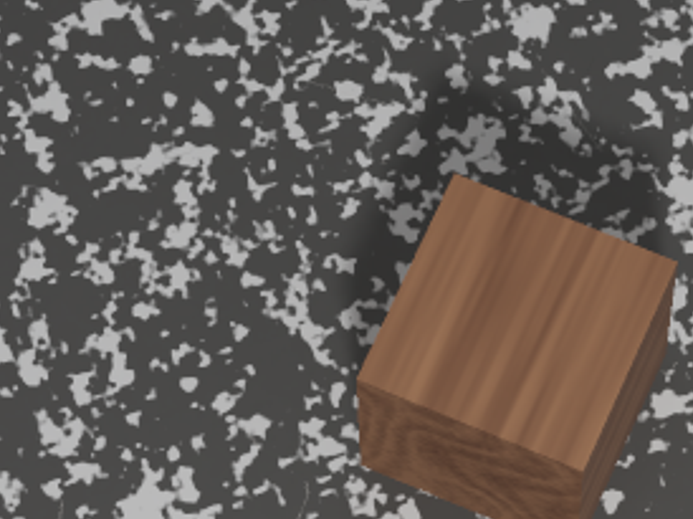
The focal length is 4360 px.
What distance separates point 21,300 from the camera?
867 mm from the camera.
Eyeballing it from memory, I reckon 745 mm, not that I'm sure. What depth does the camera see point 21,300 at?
Its depth is about 867 mm.
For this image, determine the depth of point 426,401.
Around 807 mm.
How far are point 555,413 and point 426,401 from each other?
My estimate is 24 mm.
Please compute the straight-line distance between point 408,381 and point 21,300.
Approximately 97 mm.
